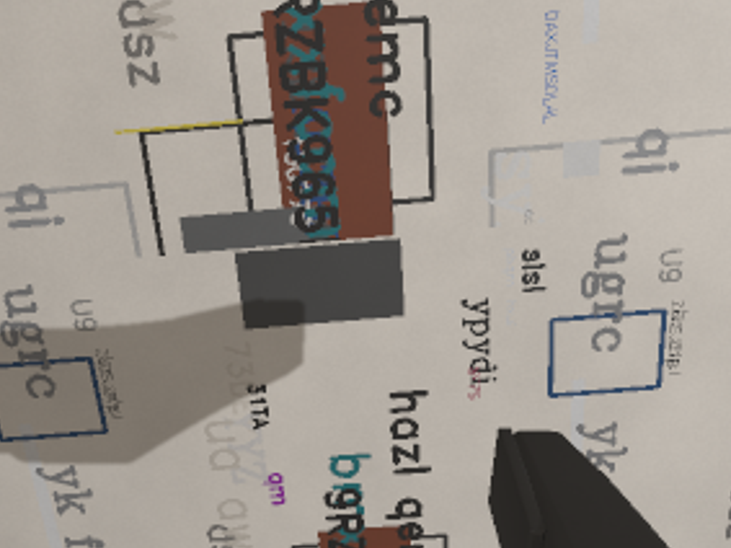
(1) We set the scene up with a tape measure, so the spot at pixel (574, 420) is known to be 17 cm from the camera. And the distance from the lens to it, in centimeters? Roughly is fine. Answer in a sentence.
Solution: The answer is 17 cm.
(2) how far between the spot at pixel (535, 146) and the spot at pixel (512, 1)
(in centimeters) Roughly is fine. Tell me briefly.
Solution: Straight line: 2 cm.
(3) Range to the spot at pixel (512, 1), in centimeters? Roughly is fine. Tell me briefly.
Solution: 14 cm.
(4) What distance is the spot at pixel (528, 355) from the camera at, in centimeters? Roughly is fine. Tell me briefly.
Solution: 16 cm.
